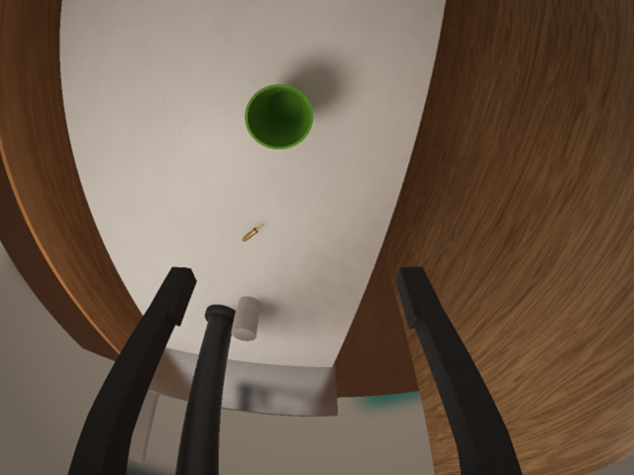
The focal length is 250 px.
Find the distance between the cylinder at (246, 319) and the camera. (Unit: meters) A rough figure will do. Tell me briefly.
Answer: 0.49 m from the camera.
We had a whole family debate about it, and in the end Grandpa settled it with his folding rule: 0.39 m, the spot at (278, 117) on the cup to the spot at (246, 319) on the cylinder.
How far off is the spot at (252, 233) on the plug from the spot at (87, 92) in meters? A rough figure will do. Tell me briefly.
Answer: Straight line: 0.4 m.
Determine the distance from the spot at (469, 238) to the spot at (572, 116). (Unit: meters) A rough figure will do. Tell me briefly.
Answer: Straight line: 0.44 m.
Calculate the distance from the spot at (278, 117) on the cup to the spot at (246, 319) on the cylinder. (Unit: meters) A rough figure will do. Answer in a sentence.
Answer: That's given as 0.39 m.
